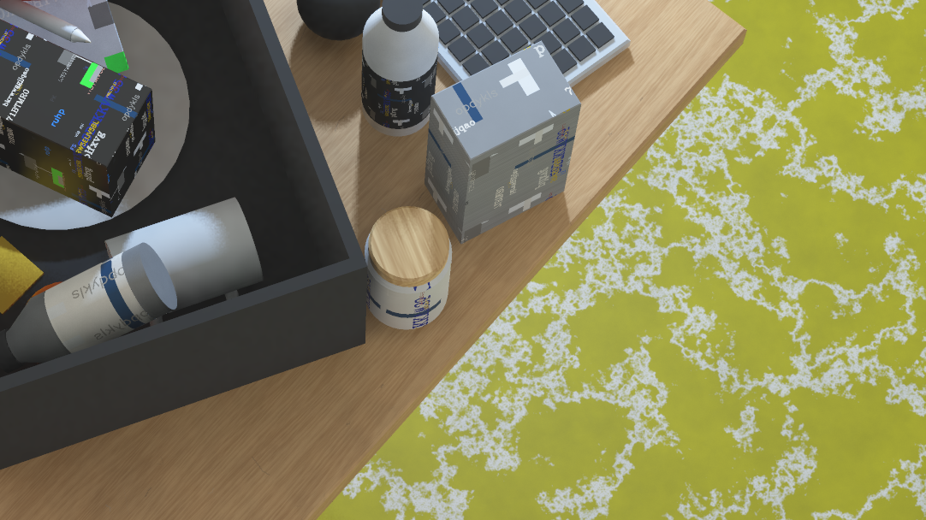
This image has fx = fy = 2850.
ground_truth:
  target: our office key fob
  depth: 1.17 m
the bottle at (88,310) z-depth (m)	2.04
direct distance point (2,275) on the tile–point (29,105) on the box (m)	0.2
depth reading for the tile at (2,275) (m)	2.18
